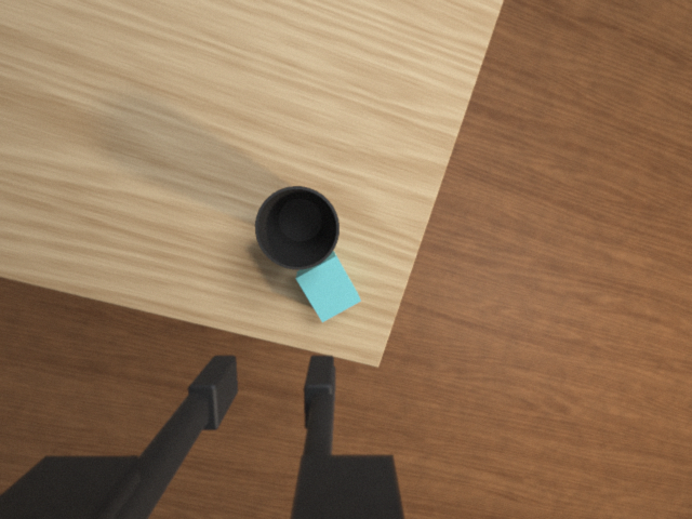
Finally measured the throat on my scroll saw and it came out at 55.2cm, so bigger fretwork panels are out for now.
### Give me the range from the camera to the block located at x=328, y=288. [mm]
451 mm.

